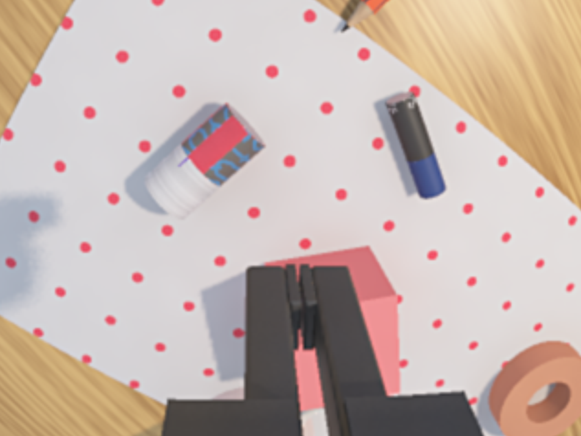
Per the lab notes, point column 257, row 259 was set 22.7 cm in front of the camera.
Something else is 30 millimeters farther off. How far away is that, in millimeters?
257 millimeters
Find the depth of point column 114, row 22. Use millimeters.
approx. 189 millimeters
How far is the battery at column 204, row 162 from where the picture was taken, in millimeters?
approx. 190 millimeters
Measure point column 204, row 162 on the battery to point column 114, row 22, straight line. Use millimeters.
approx. 61 millimeters
